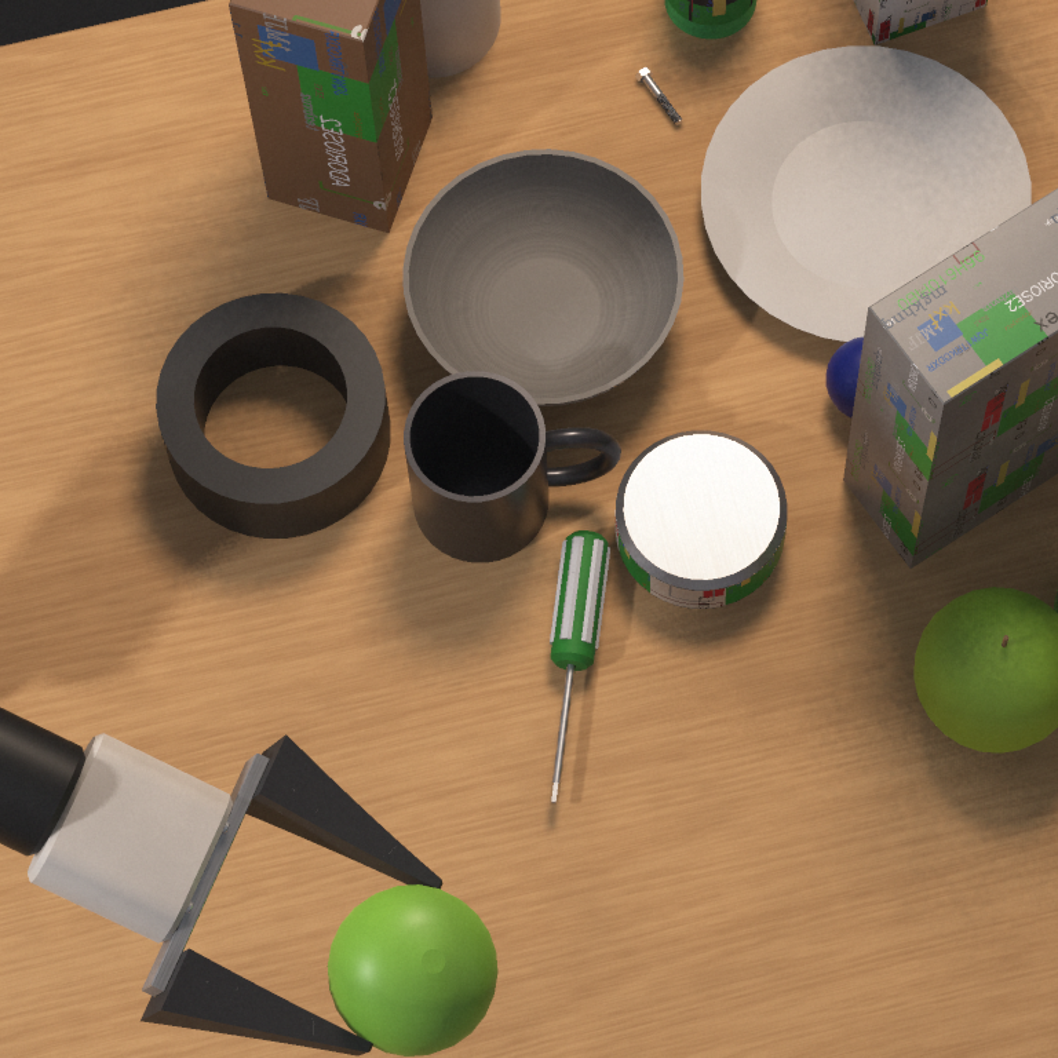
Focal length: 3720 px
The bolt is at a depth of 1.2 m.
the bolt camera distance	1.2 m
